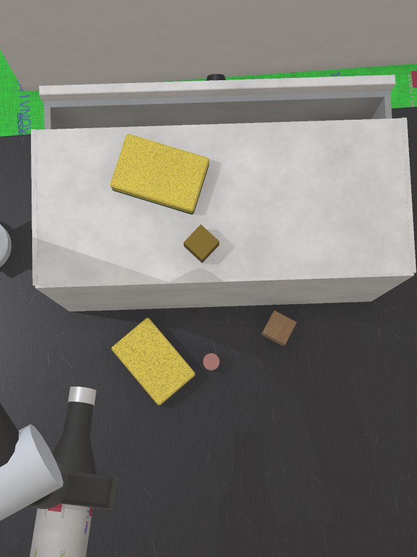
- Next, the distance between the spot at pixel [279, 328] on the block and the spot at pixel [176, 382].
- Around 17.2 cm.
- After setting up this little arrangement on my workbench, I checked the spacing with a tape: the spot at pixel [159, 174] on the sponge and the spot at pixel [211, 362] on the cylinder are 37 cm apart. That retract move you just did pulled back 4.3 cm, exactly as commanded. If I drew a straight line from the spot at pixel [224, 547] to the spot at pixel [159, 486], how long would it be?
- Around 13.1 cm.
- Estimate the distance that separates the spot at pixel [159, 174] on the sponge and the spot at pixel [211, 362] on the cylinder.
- 37 cm.
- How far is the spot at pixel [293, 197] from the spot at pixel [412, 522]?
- Around 55.9 cm.
